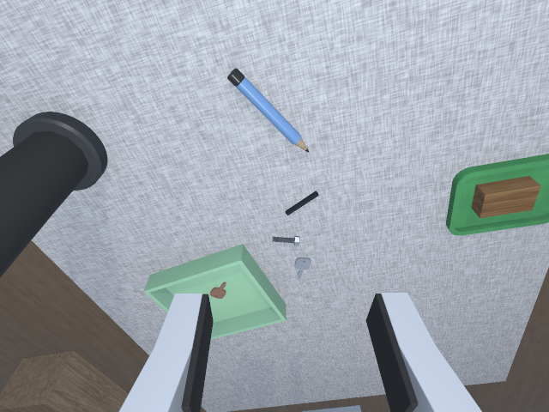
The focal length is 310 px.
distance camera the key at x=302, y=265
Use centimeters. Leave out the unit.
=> 47.5
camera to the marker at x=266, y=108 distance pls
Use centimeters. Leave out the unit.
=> 31.8
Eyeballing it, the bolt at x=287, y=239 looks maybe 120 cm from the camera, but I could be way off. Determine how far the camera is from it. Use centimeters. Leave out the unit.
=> 43.7
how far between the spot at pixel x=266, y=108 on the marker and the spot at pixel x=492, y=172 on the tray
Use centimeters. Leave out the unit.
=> 27.3
